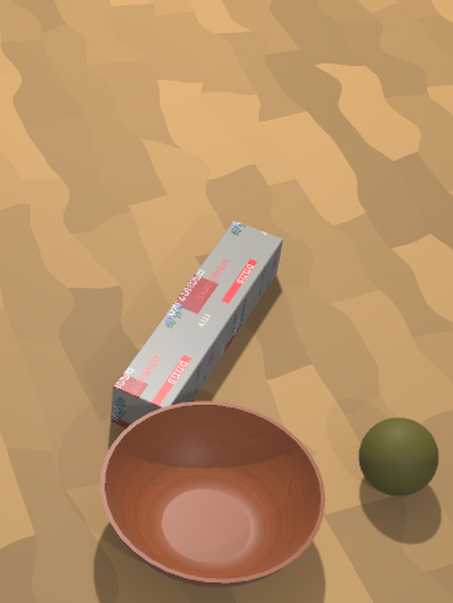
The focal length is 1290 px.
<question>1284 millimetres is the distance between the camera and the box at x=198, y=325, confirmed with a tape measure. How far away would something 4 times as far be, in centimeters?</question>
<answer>513.6 cm</answer>
